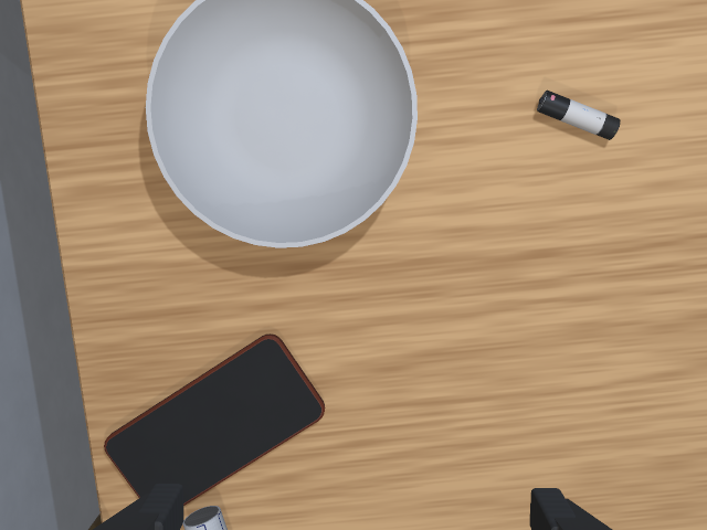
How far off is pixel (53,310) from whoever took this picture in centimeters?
Depth: 122.9 cm.
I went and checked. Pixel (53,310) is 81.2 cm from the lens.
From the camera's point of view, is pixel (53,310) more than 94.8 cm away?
no
